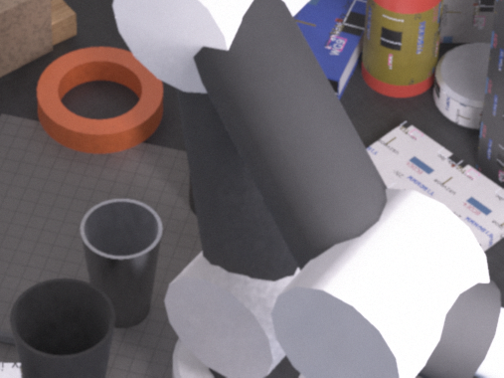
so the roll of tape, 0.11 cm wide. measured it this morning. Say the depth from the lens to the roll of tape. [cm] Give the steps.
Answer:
0.11 cm can't be right, so I'll go by the picture.
True size ≈ 11.1 cm
Opposite edges: (38, 100), (162, 100)
Size in the image = 162 − 38 = 124 px
Focal length ≈ 2610 px
Distance from the camera = focal length × true size ÷ size in the image = 2610 × 11.1 ÷ 124 = 233.6 cm
